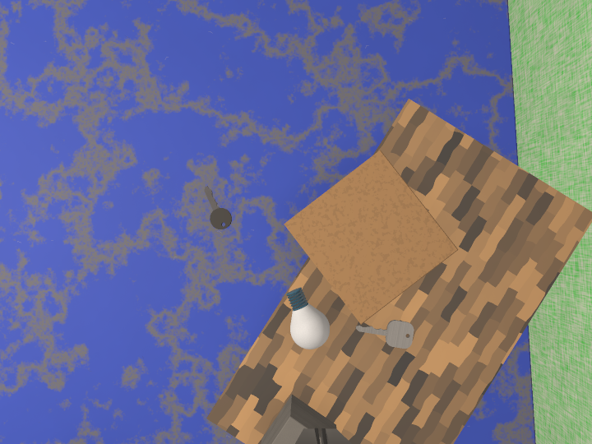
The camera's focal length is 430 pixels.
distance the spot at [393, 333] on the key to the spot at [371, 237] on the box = 11.6 centimetres.
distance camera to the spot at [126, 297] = 43.6 centimetres.
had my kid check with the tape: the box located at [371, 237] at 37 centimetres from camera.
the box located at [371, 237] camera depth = 37 centimetres.
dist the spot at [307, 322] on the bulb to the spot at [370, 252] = 9 centimetres.
